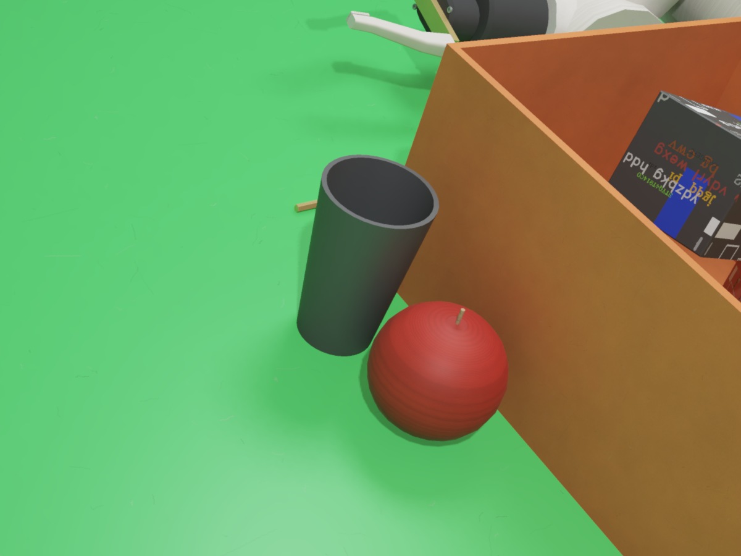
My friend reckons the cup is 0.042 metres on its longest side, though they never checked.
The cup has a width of 0.059 metres.
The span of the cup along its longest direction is 0.121 metres.
